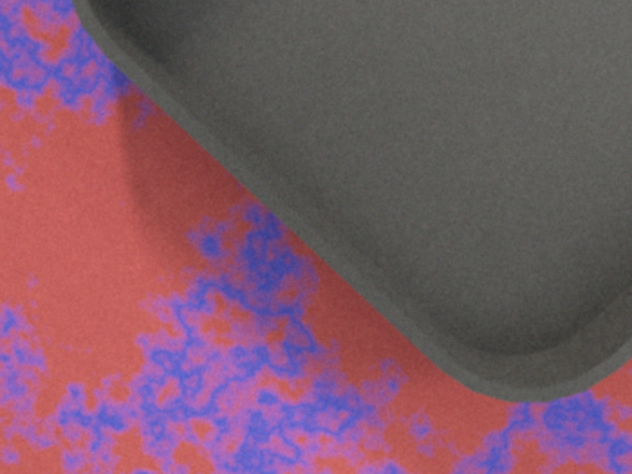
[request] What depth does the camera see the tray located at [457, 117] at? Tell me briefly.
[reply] Somewhere near 24.4 centimetres.
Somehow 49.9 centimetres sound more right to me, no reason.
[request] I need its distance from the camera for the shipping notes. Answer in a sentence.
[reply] The depth is 24.4 centimetres.
